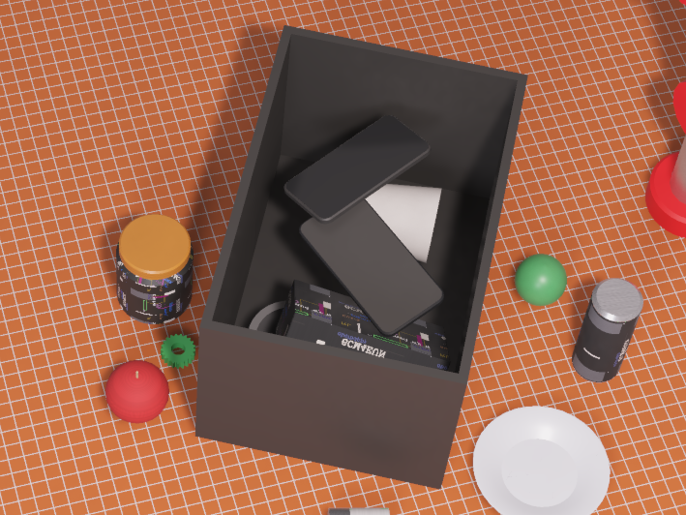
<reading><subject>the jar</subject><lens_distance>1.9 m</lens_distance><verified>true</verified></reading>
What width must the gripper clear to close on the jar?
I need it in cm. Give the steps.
Distance ≈ 190.0 cm (your figure)
Endpoints: (116, 269), (192, 269)
Span in the image = 192 - 116 = 76 px
Focal length ≈ 2170 px
Actual span = distance * span in the image / focal length = 190.0 * 76 / 2170 = 6.7 cm
